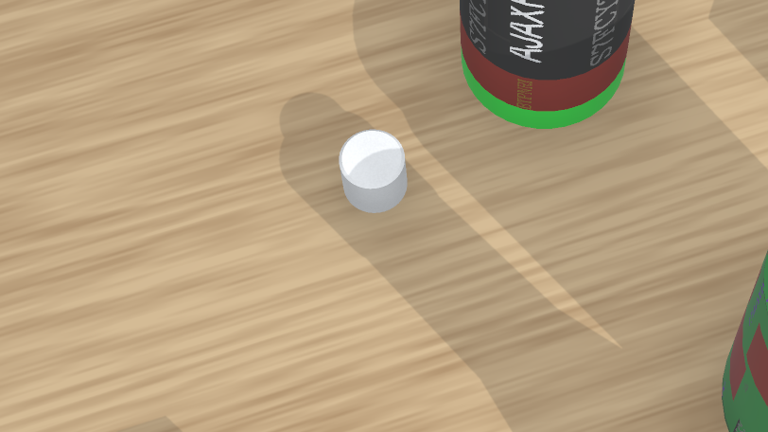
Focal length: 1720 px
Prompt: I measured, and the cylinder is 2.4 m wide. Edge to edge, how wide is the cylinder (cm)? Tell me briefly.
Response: That 2.4 m doesn't fit this picture. I'd estimate 2.4 centimeters.

